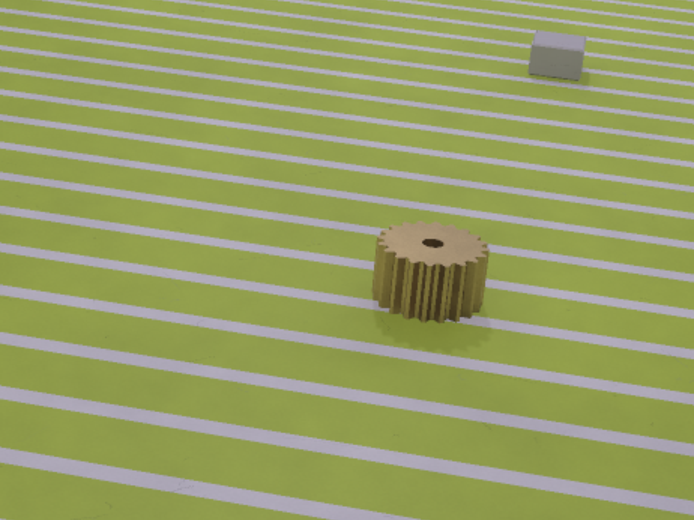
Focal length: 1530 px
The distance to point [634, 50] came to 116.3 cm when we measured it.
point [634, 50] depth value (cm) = 116.3
